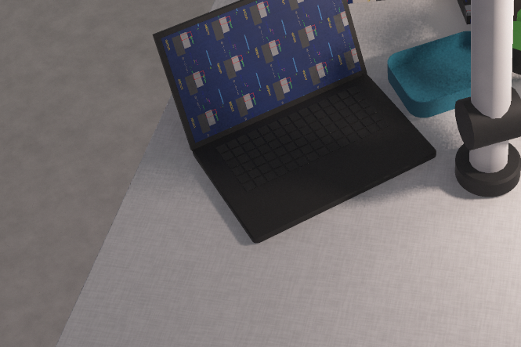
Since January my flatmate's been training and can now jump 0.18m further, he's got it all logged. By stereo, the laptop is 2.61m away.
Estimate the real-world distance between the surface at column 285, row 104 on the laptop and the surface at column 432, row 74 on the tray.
0.35m

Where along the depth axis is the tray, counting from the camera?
2.7m

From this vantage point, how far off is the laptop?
2.61m

